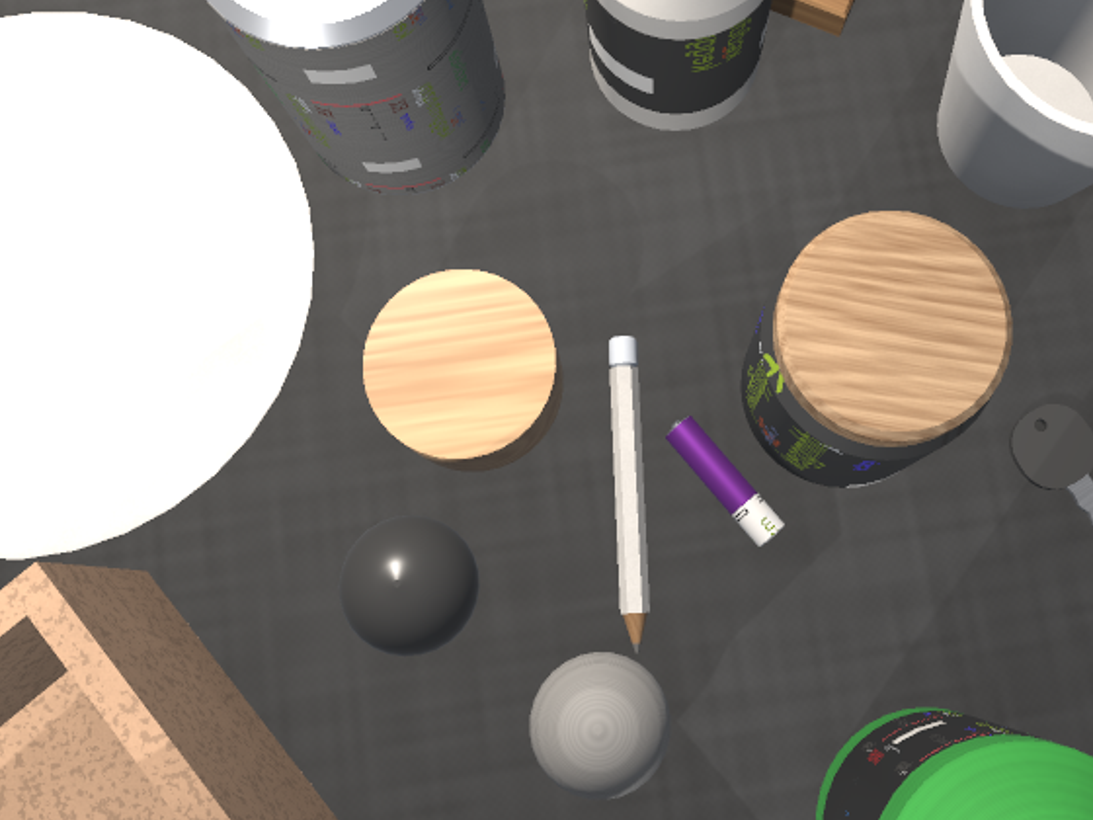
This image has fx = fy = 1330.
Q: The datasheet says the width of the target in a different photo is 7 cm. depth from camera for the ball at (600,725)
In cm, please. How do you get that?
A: Actual size ≈ 3.8 cm
Edge pixels: (537, 694), (663, 757)
Size in the image = √((663 - 537)² + (757 - 694)²) = 141 px
Distance from the camera = focal length · actual size / size in the image = 1330 · 3.8 / 141 = 35.8 cm
